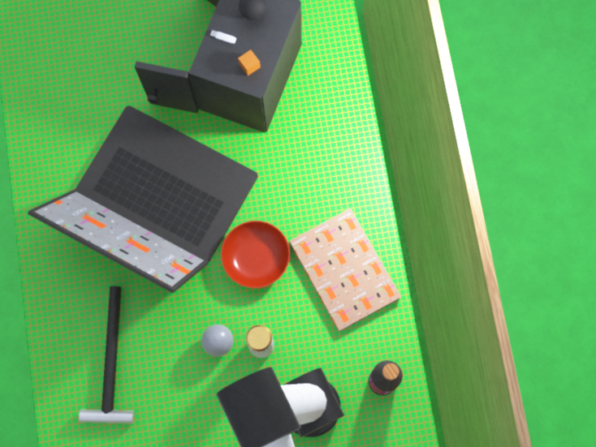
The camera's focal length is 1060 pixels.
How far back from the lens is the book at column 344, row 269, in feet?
7

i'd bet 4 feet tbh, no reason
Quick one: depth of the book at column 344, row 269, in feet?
7

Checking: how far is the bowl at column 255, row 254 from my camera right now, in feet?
7

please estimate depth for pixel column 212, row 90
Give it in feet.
7

